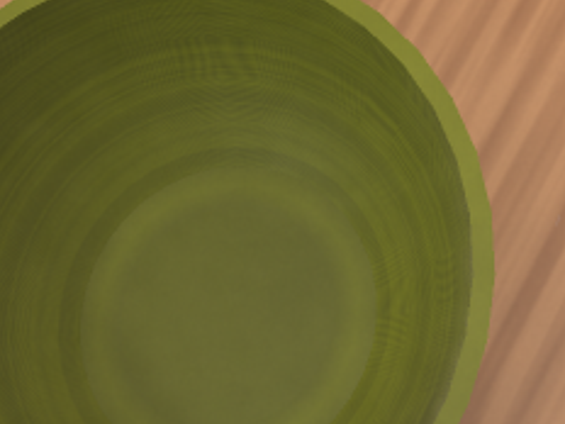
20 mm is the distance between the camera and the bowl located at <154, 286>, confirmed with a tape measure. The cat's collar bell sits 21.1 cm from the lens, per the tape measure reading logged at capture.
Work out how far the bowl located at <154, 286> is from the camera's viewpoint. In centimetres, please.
Roughly 20 cm. The 20 mm figure must have the wrong number or unit.
